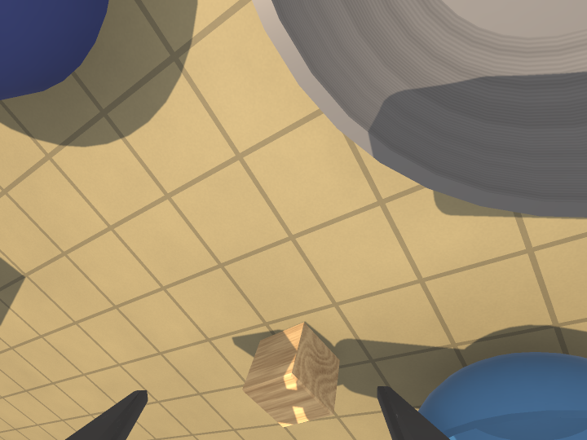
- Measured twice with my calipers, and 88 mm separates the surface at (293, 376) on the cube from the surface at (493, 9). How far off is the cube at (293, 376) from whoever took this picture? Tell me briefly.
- 88 mm from the camera.
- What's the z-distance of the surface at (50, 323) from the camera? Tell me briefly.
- The depth is 134 mm.
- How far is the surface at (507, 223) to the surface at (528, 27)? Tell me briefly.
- 39 mm
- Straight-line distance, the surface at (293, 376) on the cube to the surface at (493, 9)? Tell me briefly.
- Straight line: 88 mm.
